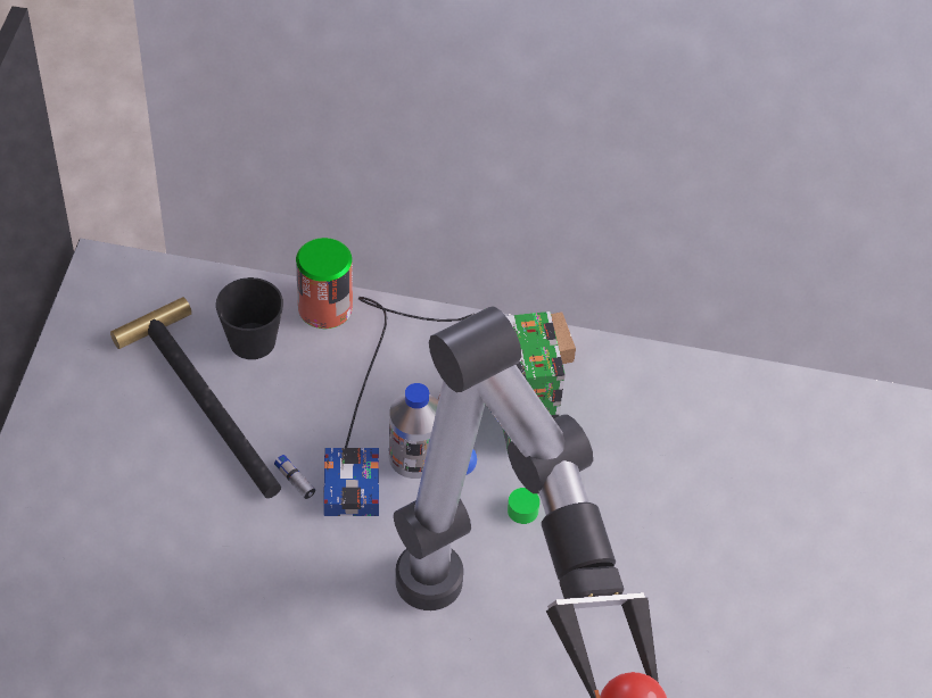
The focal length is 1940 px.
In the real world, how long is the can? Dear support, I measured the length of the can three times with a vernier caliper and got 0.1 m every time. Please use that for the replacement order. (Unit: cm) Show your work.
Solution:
Physical span = 10.0 cm (from the question)
There's nothing to calculate: the length is 10.0 cm.
